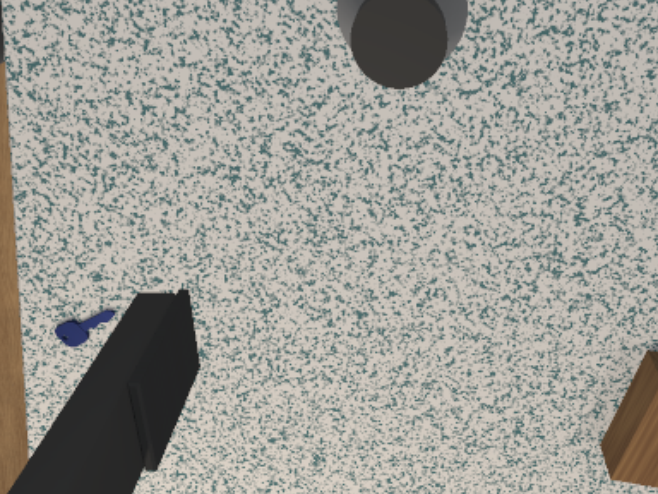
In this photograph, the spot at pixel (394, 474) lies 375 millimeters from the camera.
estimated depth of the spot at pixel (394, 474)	375 millimeters
